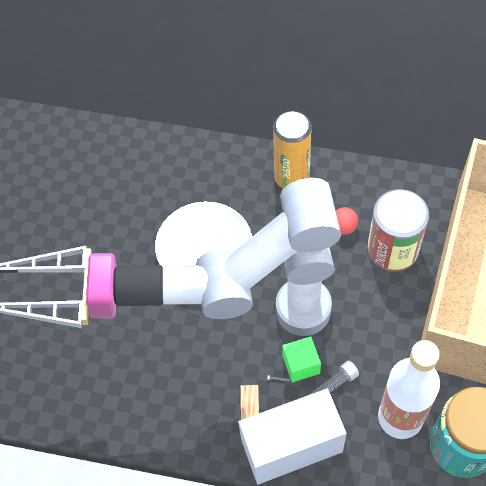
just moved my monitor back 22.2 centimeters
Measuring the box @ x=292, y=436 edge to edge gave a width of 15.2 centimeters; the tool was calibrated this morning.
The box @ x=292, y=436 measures 15.2 centimeters across.
